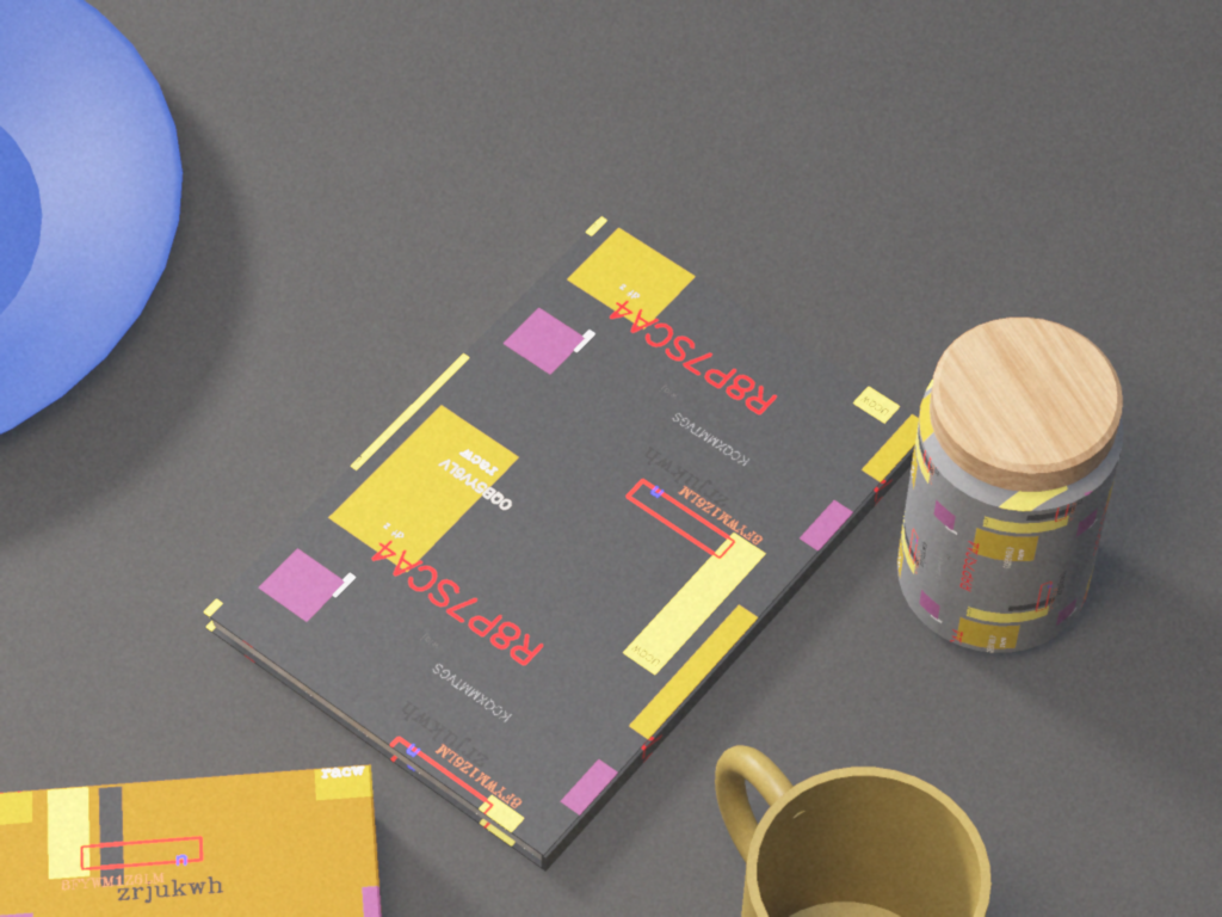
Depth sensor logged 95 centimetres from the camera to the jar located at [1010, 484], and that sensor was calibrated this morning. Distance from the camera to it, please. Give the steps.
Distance ~ 95.0 cm (as stated)
So the depth is 95.0 cm.
